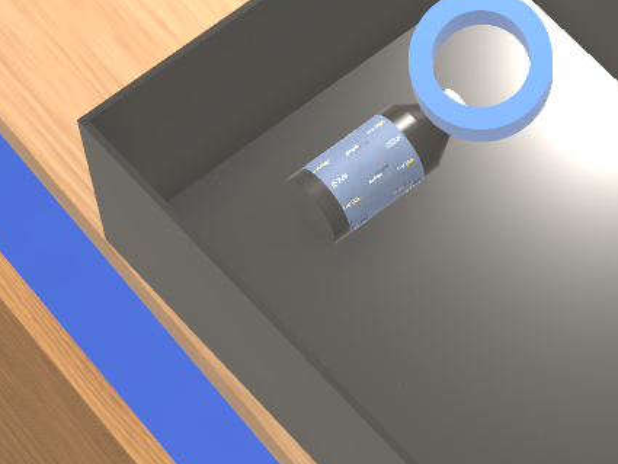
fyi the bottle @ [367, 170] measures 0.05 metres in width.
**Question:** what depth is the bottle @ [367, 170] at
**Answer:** 2.37 metres.

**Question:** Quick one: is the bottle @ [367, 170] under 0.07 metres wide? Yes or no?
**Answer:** Yes.

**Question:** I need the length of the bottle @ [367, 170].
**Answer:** 0.1 metres.

